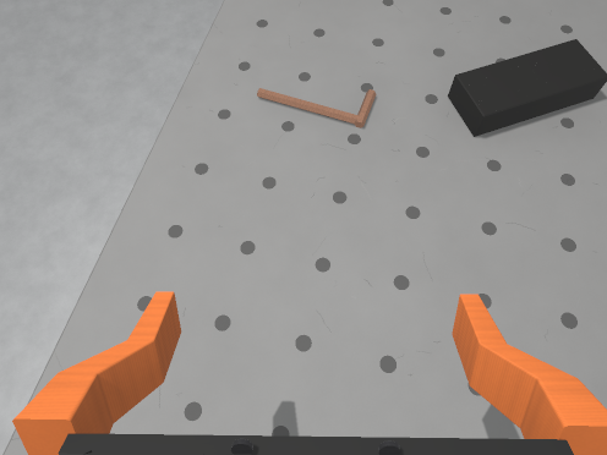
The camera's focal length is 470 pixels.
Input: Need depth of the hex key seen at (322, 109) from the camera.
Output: approximately 0.347 m
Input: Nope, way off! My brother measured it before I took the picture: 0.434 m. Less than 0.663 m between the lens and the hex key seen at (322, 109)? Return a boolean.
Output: true
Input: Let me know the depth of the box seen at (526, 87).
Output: approximately 0.409 m
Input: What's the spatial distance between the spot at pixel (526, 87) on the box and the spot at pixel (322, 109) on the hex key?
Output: approximately 0.183 m
